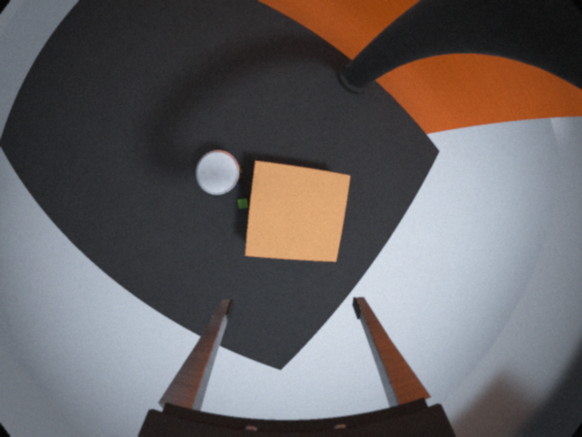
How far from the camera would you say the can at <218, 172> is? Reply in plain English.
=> I'd say 0.34 metres.
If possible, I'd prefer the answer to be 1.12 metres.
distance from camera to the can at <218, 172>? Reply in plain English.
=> Roughly 0.34 metres.
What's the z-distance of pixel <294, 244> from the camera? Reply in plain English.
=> Estimated at 0.41 metres.
